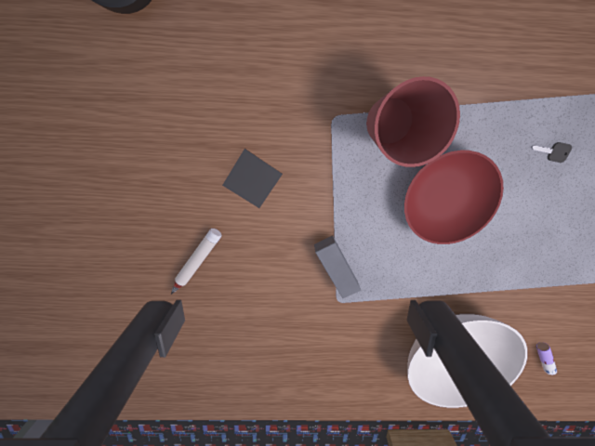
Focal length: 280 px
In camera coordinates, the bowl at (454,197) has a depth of 381 mm.
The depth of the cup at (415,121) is 336 mm.
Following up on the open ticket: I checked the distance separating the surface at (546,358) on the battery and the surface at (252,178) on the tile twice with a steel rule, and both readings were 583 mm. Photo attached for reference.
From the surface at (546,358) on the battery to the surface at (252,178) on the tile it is 583 mm.
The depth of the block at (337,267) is 392 mm.
